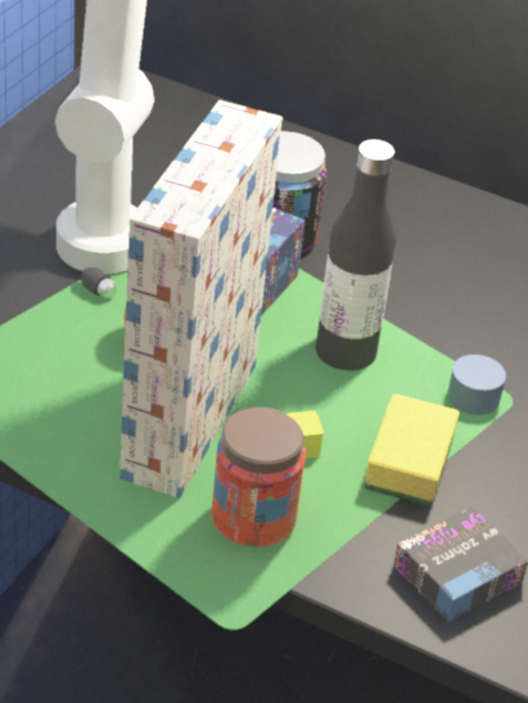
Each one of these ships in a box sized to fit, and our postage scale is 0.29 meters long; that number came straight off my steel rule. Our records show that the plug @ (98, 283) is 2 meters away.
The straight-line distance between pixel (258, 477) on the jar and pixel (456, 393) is 0.35 meters.
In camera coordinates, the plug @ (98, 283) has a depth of 2 meters.
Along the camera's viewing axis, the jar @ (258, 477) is 1.65 meters out.
